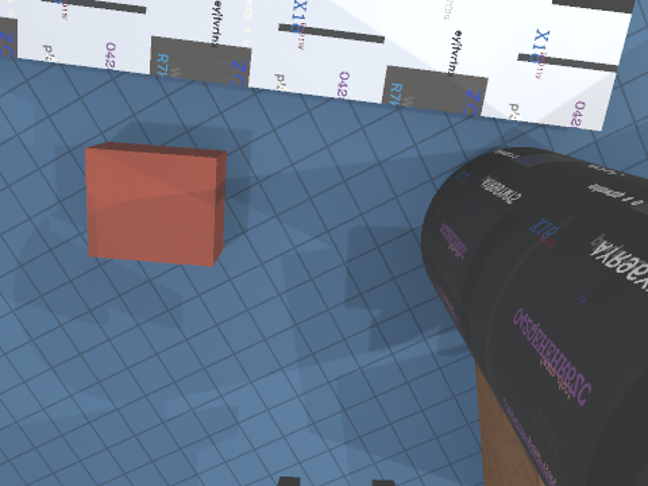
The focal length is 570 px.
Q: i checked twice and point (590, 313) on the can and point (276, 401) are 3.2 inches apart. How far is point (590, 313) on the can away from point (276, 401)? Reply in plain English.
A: The answer is 3.2 inches.
